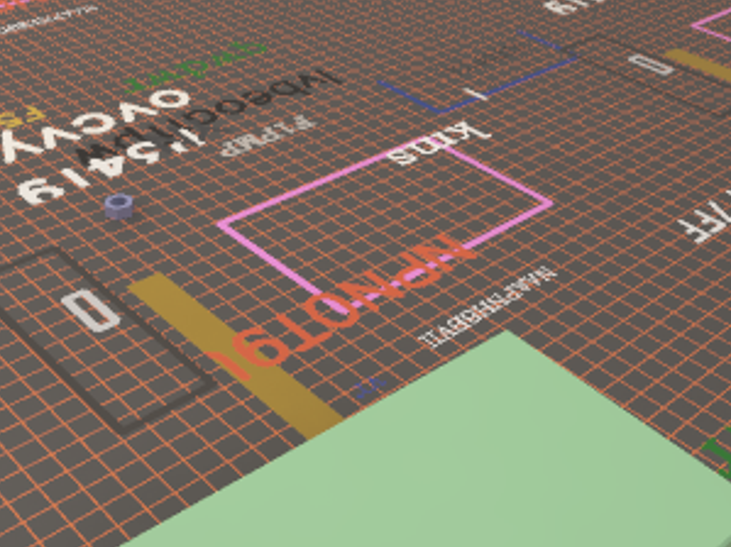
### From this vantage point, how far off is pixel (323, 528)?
About 0.215 m.

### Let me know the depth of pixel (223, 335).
The depth is 0.341 m.

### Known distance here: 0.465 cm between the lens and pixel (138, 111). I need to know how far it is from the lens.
Roughly 0.465 m. The 0.465 cm figure must have the wrong number or unit.

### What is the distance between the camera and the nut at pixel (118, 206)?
Around 0.392 m.

